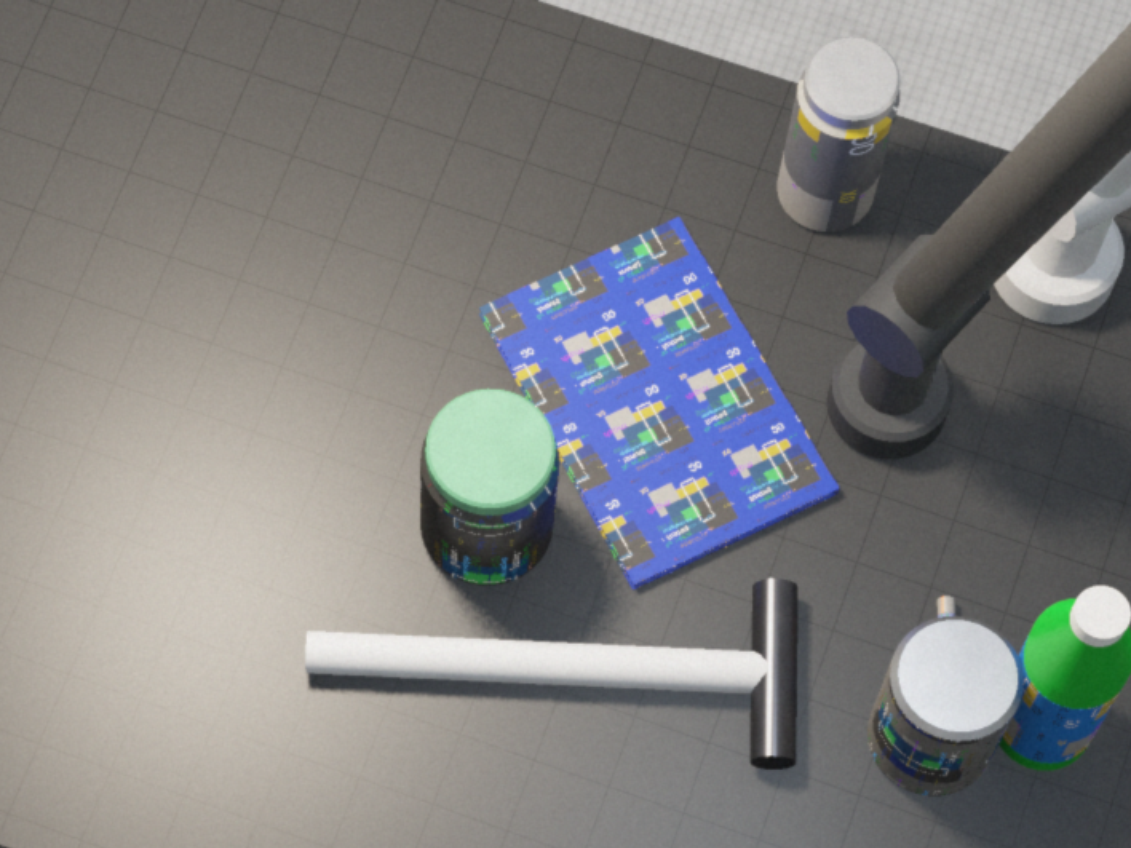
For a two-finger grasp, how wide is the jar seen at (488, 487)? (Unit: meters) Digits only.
0.08
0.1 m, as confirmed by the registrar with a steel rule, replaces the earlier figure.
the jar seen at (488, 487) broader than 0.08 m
Yes
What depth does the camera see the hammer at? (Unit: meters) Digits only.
2.54
